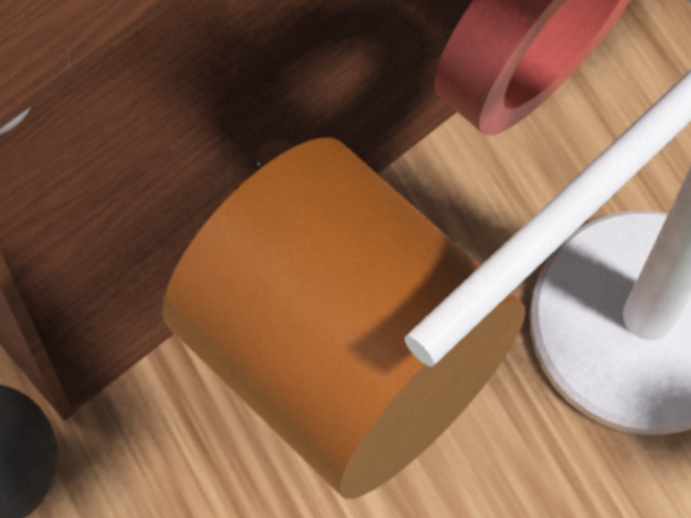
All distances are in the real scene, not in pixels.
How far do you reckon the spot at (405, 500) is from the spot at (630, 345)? 12.8 centimetres
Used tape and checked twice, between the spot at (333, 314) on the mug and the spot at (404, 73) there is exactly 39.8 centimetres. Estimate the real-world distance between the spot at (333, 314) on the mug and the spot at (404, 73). 39.8 centimetres
